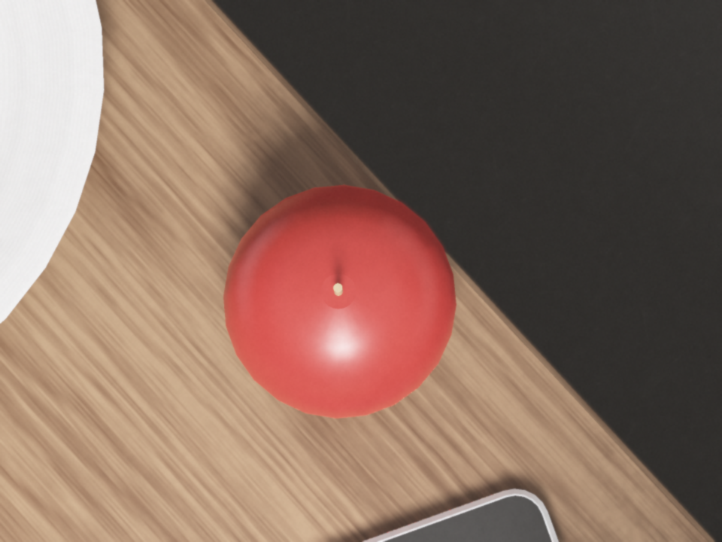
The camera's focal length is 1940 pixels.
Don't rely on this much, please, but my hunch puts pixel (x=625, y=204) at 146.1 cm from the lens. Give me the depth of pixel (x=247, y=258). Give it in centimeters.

57.1

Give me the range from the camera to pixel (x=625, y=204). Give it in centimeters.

153.8

